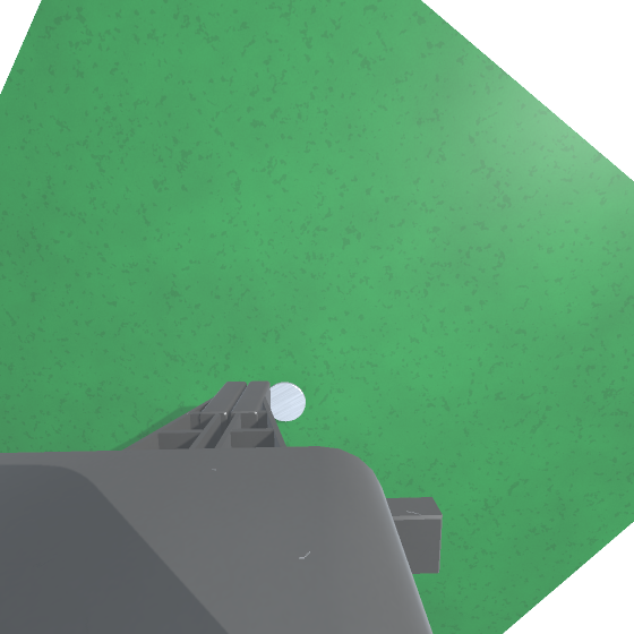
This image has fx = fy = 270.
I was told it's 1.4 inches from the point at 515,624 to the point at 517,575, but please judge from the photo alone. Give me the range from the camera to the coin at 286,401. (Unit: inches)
It's about 6.3 inches away.
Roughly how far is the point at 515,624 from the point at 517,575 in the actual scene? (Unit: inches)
Somewhere around 1.6 inches.
